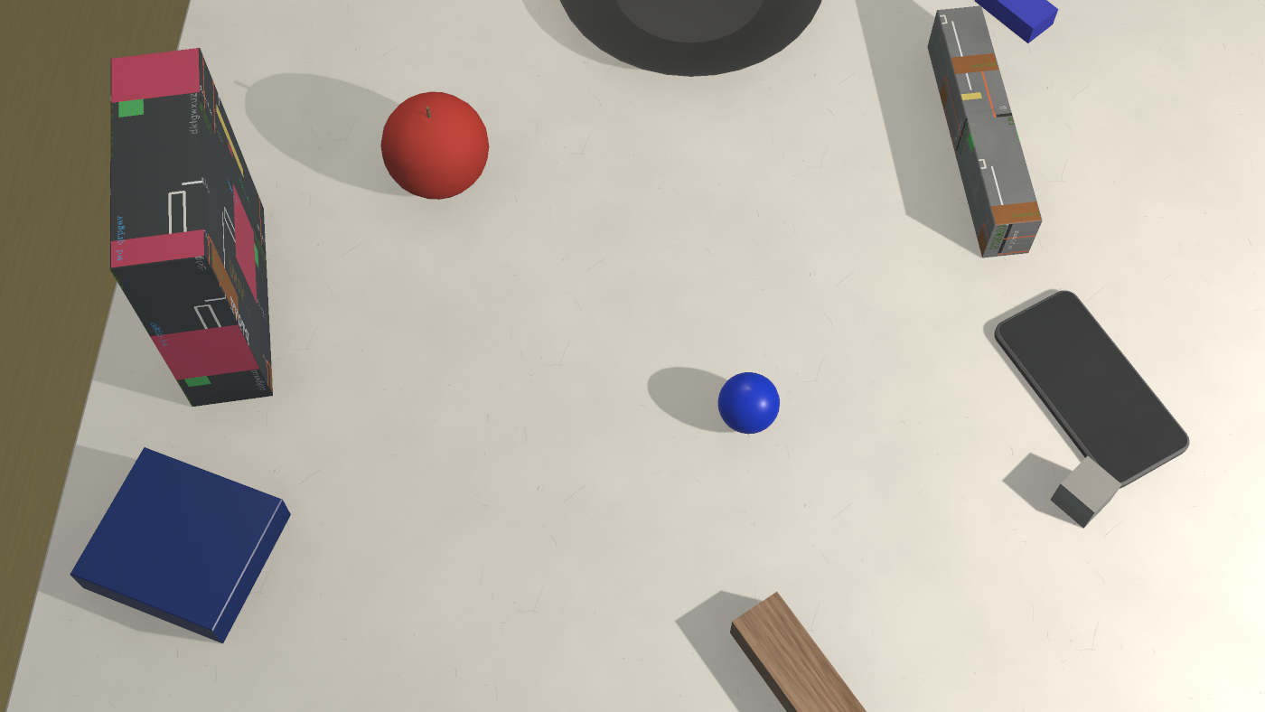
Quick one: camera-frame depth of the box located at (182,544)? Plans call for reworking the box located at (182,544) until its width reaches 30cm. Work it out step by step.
Actual span: about 11.0 cm
Opposite edges: (106, 513), (258, 574)
Apparent span = sqrt((258 - 106)^2 + (574 - 513)^2) = 164 px
Focal length: about 1550 px
Distance from the camera = focal length * actual span / apparent span = 1550 * 11.0 / 164 = 104.0 cm
